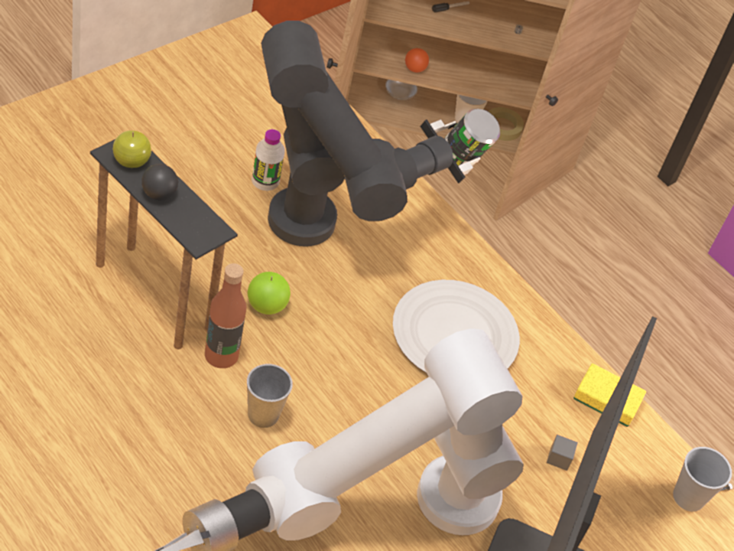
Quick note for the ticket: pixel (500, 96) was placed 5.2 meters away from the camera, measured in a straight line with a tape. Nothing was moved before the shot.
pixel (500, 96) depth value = 5.2 meters.
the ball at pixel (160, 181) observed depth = 3.01 meters.
